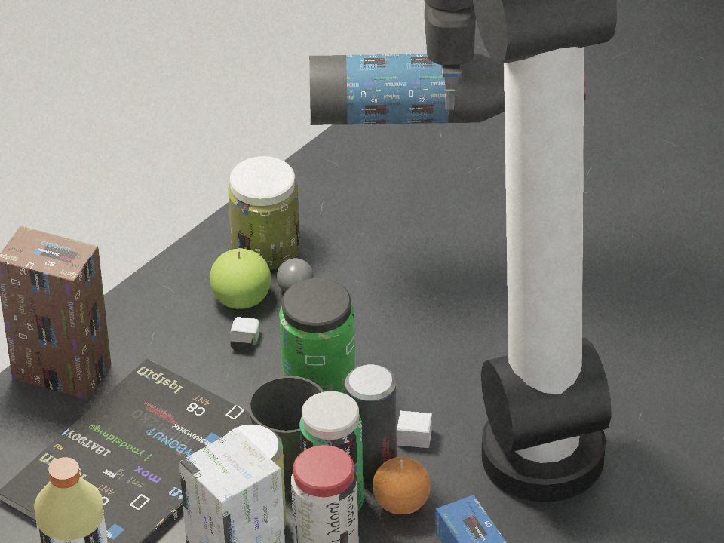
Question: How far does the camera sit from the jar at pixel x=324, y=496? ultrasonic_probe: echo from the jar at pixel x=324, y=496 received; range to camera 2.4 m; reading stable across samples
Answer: 2.4 m.

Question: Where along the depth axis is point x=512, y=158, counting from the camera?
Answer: 2.33 m.

